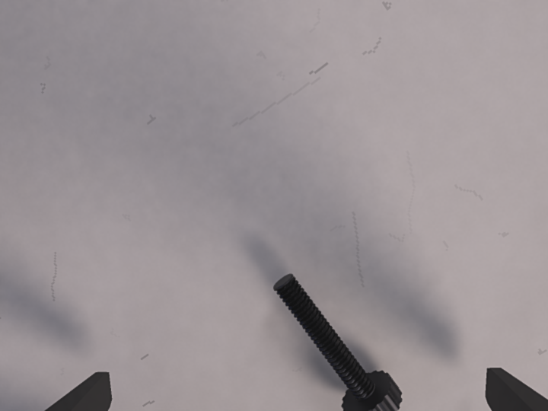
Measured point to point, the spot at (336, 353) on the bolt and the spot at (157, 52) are 0.08 m apart.
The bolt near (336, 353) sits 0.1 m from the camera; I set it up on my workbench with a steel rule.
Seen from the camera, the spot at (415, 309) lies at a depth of 0.11 m.
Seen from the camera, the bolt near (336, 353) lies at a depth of 0.1 m.
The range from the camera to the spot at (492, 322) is 0.11 m.
